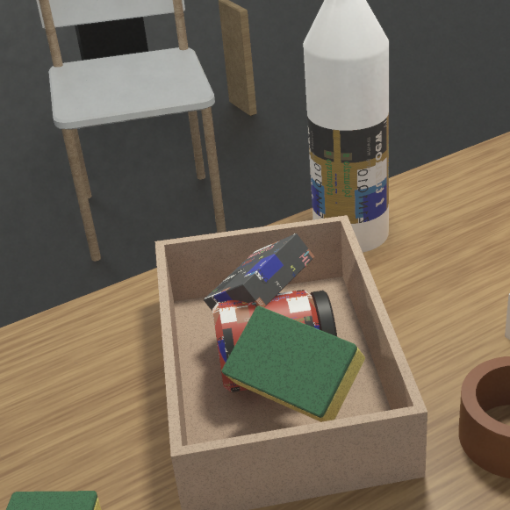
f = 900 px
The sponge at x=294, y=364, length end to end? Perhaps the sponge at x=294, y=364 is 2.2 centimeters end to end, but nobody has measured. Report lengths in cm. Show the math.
Depth ~ 74.7 cm
Endpoints: (239, 338), (349, 388)
Apparent size = sqrt((349 - 239)**2 + (388 - 338)**2) = 121 px
Physical size = depth * apparent size / focal length = 74.7 * 121 / 900 = 10.0 cm
